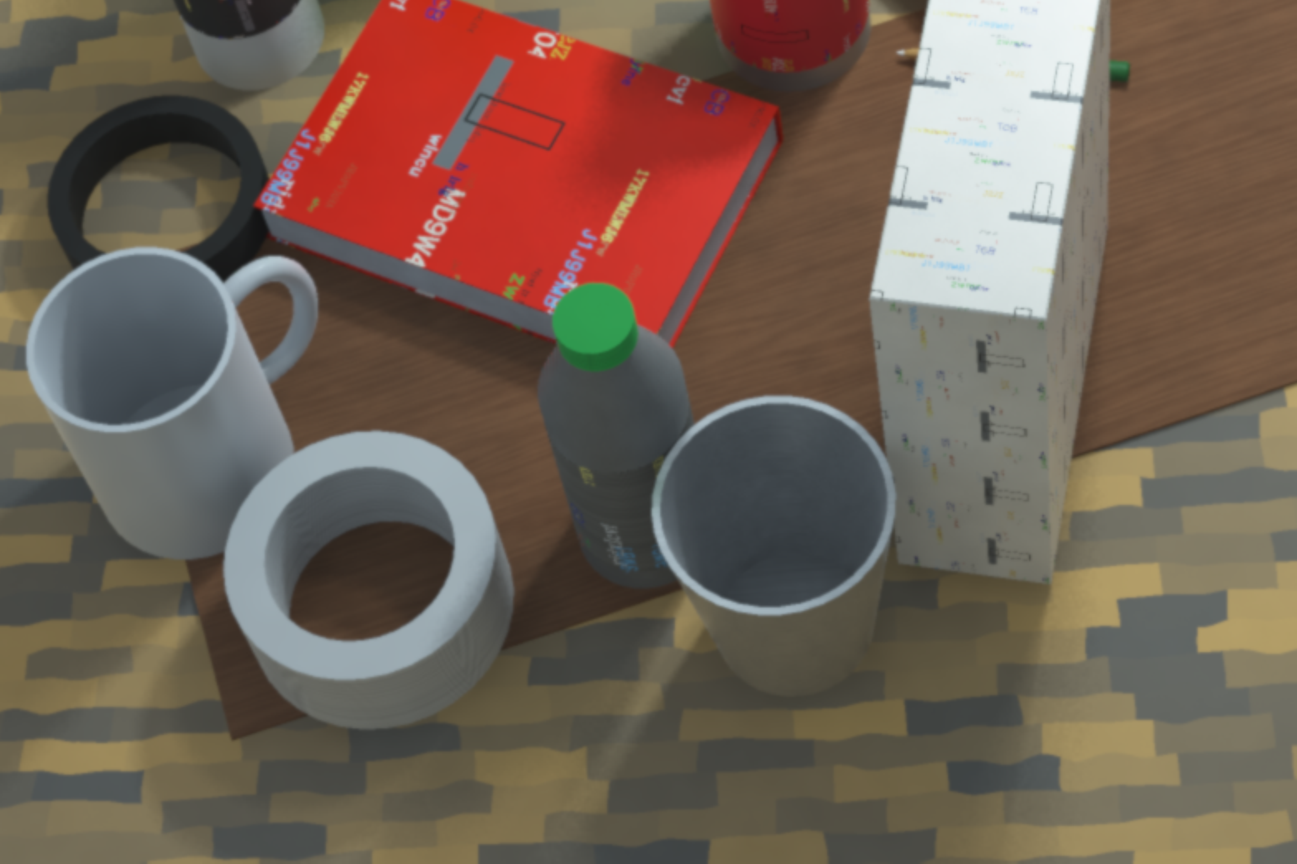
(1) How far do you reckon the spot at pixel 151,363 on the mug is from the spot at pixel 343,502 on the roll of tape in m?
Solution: approx. 0.11 m
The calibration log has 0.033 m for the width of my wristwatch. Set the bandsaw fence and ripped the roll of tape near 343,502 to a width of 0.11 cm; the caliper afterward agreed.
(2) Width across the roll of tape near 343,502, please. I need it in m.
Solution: That 0.11 cm doesn't fit this picture. I'd estimate 0.11 m.
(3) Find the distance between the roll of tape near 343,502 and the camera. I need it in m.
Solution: approx. 1.3 m
